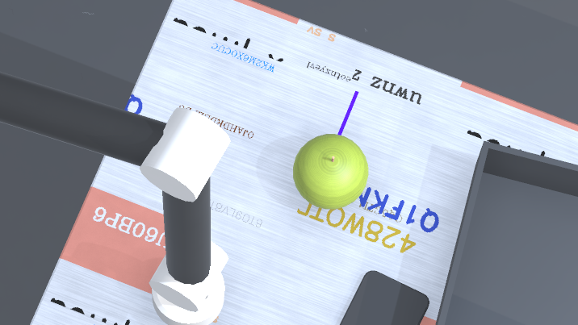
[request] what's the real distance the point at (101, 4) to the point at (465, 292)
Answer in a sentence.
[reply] That's roughly 0.94 m.
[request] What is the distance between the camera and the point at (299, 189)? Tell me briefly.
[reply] Depth: 2.61 m.
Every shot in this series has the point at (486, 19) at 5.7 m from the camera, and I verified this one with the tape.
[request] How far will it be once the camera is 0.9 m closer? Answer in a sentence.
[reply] That would be 4.8 m.
